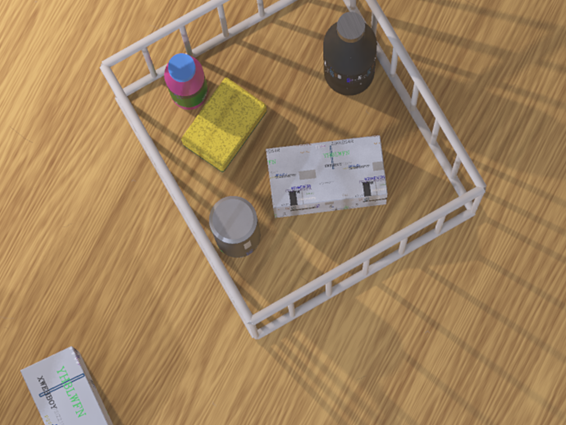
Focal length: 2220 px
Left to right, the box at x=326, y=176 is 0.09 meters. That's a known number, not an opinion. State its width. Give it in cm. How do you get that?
Real size ≈ 9.0 cm (given)
So the width is 9.0 cm.
